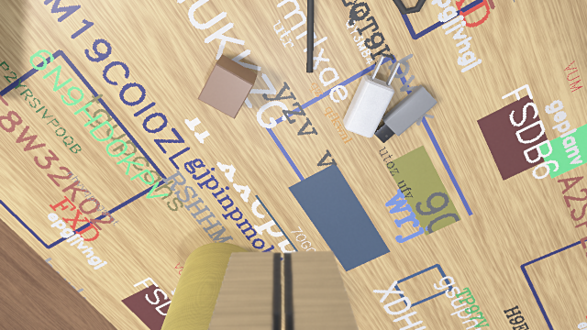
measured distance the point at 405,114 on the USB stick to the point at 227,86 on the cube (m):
0.135
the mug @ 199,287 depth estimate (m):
0.346
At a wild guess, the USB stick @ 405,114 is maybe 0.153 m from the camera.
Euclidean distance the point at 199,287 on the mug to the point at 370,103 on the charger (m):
0.195
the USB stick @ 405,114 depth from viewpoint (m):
0.333
